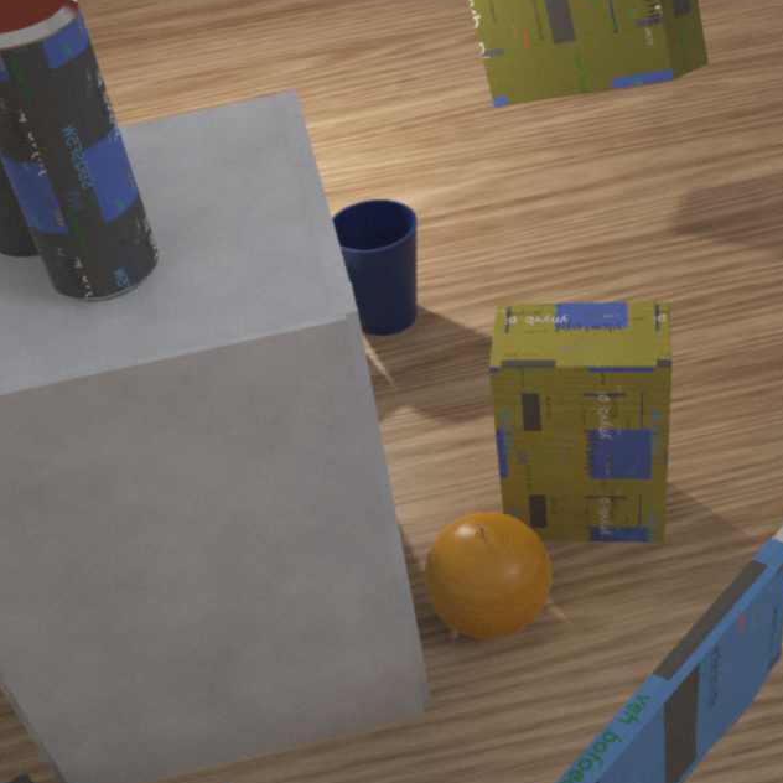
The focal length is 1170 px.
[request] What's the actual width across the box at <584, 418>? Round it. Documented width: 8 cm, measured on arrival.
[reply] 8 cm
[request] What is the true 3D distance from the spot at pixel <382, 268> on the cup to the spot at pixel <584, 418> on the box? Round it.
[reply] 21 cm
